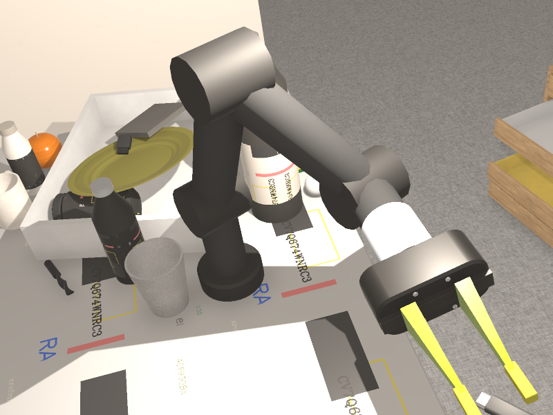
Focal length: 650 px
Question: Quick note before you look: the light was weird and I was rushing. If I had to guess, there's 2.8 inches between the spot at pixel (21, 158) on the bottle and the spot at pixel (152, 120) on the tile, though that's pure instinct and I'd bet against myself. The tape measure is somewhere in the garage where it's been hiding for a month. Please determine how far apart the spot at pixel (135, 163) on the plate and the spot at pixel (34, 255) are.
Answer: 9 inches

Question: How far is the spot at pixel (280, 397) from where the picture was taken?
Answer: 32 inches

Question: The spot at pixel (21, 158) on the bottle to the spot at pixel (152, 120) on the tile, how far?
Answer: 9.5 inches

